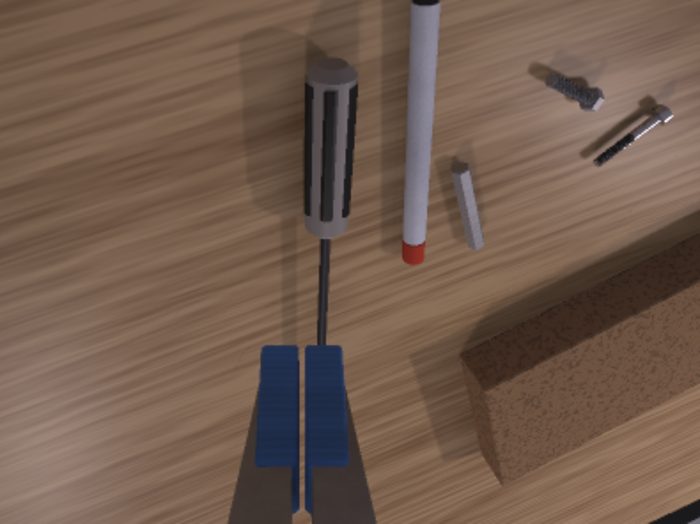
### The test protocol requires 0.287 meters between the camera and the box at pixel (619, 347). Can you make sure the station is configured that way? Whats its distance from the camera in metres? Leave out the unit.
0.32

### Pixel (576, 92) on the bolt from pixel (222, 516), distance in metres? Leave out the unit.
0.258

